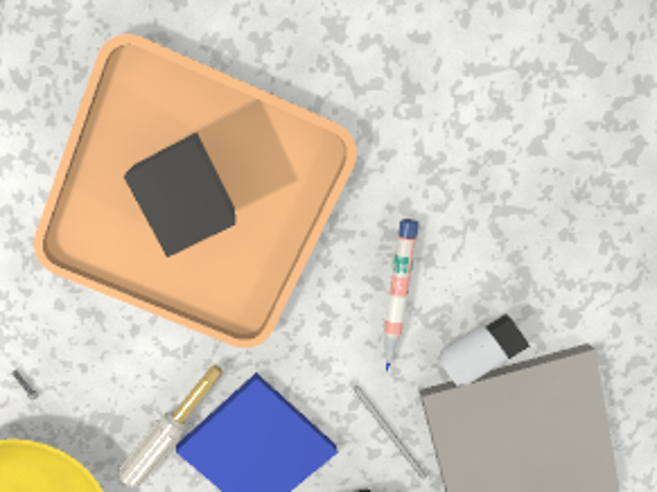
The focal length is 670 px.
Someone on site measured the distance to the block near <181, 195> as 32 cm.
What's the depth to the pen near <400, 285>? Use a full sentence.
Seen from the camera, the pen near <400, 285> lies at a depth of 38.5 cm.

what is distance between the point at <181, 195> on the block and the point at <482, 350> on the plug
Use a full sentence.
The direct distance between the point at <181, 195> on the block and the point at <482, 350> on the plug works out to 19 cm.

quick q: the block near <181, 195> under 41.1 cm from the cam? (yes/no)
yes

